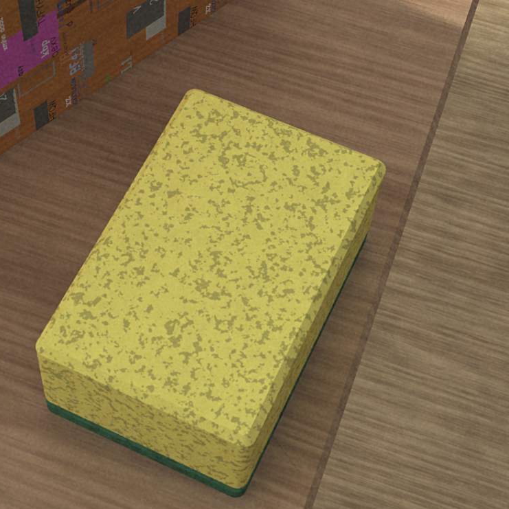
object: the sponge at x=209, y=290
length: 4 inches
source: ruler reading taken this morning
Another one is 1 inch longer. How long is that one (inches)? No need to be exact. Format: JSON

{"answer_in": 5}

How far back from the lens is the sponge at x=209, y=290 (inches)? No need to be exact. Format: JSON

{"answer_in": 13}

